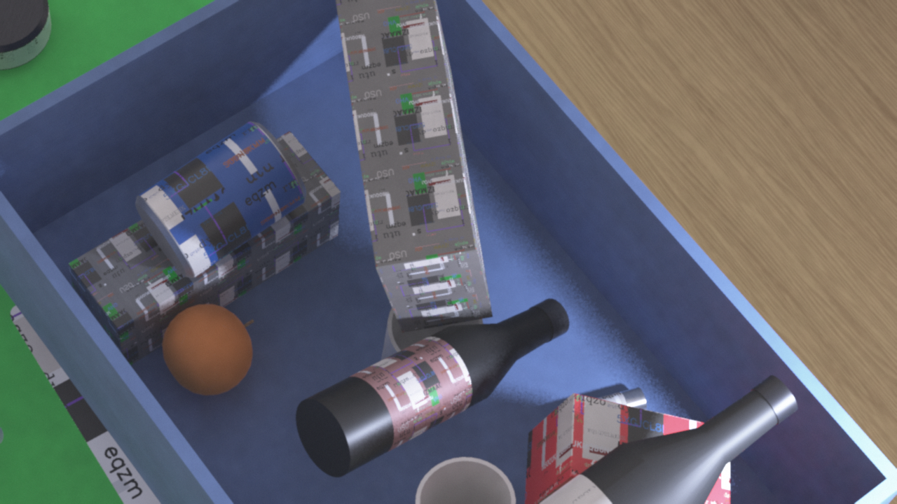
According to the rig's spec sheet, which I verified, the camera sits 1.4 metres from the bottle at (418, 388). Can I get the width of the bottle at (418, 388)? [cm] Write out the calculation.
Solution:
Depth = 140.0 cm (from the question)
Opposite edges: (416, 343), (453, 416)
Span in pixels = sqrt((453 - 416)**2 + (416 - 343)**2) = 82 px
Focal length ~ 1960 px
Real span = depth * span in pixels / focal length = 140.0 * 82 / 1960 = 5.9 cm
